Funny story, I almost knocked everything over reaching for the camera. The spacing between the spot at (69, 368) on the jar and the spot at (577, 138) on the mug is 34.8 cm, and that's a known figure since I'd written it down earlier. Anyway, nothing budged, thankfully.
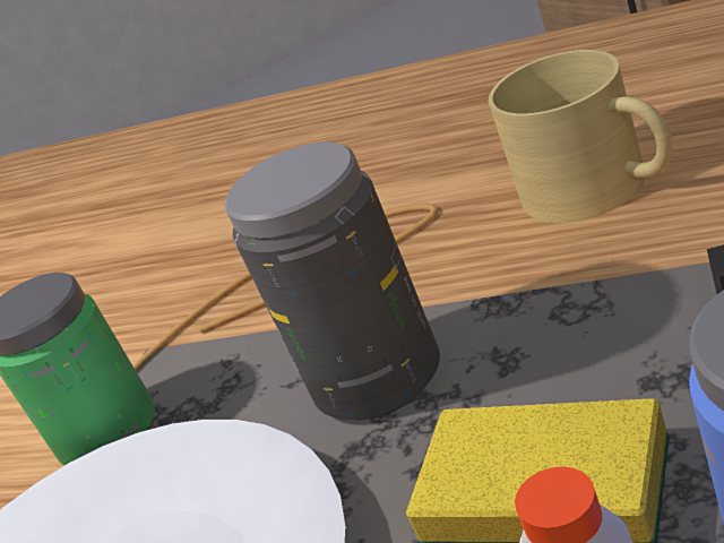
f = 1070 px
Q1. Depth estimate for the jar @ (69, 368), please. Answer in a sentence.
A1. It's 64.1 cm away.

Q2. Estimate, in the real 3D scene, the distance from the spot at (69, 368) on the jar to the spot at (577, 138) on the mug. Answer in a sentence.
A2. The answer is 34.8 cm.

